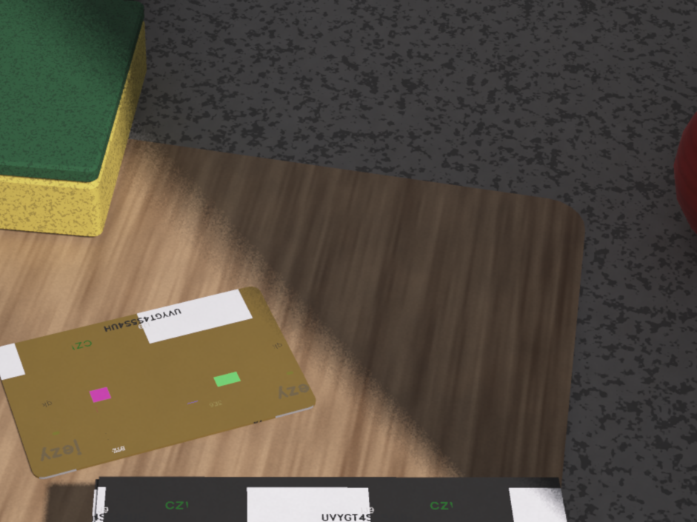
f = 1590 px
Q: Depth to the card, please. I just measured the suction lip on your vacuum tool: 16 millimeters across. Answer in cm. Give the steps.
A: Physical span ≈ 8.6 cm
Edge pixels: (13, 415), (287, 343)
Apparent span = √((287 - 13)² + (415 - 343)²) = 283 px
Distance = focal length × physical span / apparent span = 1590 × 8.6 / 283 = 48.3 cm
